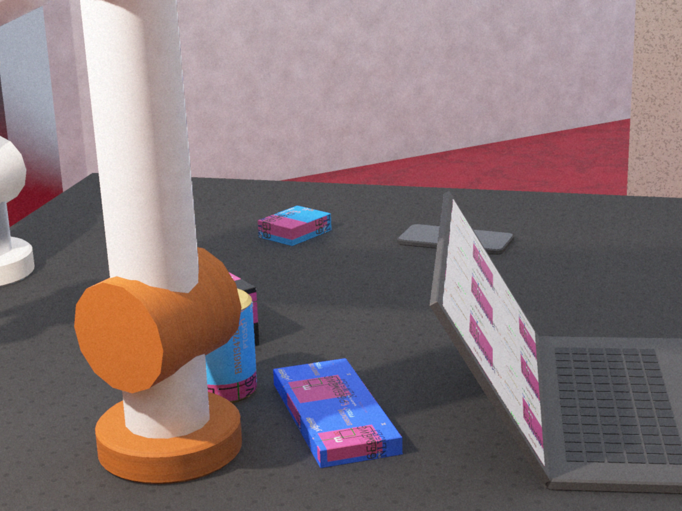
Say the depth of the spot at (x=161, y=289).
1181 millimeters

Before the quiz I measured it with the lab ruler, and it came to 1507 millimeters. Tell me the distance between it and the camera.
1507 millimeters

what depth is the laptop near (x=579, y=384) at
1743 millimeters

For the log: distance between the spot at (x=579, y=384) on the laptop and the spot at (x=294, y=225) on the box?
779 millimeters

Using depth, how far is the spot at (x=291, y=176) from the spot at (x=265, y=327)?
3754 millimeters

